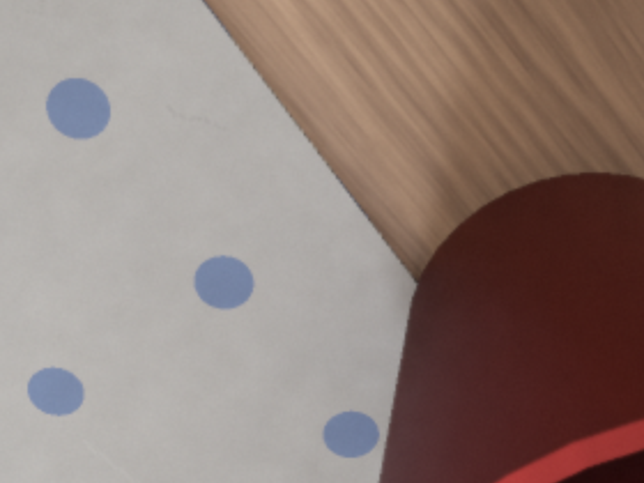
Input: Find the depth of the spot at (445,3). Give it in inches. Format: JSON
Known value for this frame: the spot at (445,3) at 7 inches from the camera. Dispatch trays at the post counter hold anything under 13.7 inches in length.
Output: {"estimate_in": 7}
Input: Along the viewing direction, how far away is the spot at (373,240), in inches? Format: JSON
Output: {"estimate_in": 7.6}
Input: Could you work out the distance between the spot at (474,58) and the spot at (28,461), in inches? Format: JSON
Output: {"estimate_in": 4}
